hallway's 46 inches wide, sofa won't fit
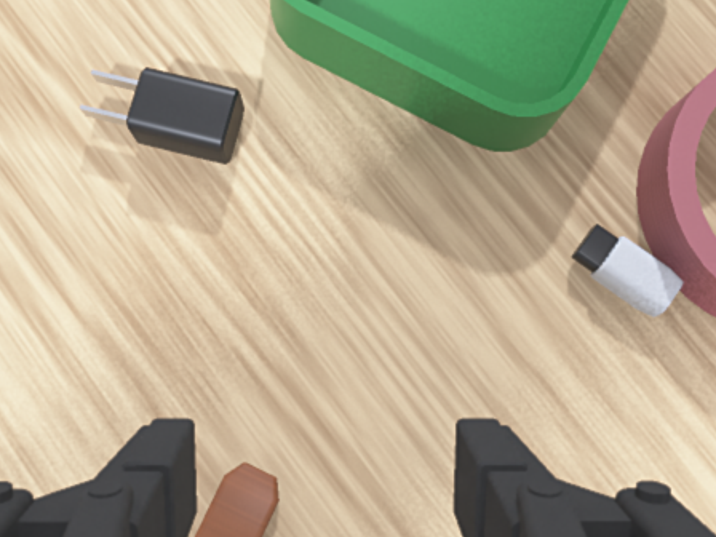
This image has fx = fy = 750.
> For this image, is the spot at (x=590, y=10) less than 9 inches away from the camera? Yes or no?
no
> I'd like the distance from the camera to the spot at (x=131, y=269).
around 9.8 inches
